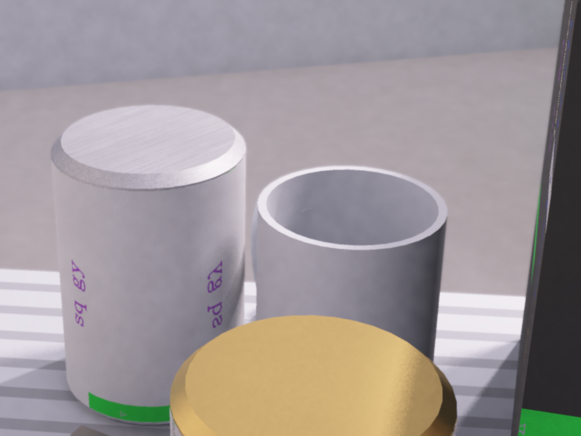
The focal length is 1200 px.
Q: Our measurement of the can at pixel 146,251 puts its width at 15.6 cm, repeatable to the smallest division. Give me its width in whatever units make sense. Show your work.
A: Real size = 15.6 cm (your figure)
There's nothing to calculate: the width is 15.6 cm.
